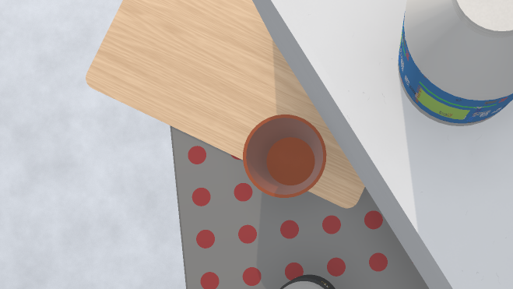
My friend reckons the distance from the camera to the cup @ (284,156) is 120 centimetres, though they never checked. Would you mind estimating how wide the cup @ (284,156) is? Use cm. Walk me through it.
Depth ≈ 109.4 cm
Endpoints: (243, 156), (325, 156)
Size in pixels = 325 - 243 = 82 px
Focal length ≈ 1200 px
Real size = depth · size in pixels / focal length = 109.4 · 82 / 1200 = 7.5 cm
